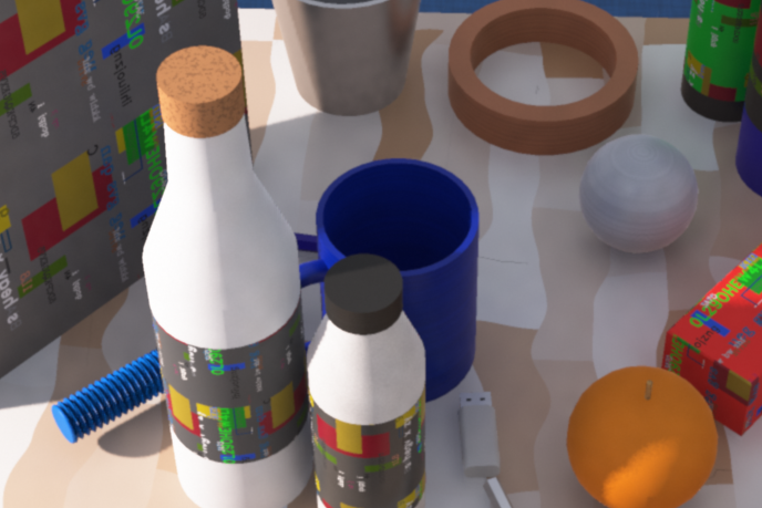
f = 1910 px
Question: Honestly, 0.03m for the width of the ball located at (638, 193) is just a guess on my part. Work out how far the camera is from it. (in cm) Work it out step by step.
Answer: Physical size: about 5.6 cm
Edges: (596, 235), (680, 151)
Size in the image = sqrt((680 - 596)^2 + (235 - 151)^2) = 119 px
Depth = focal length * physical size / size in the image = 1910 * 5.6 / 119 = 89.9 cm
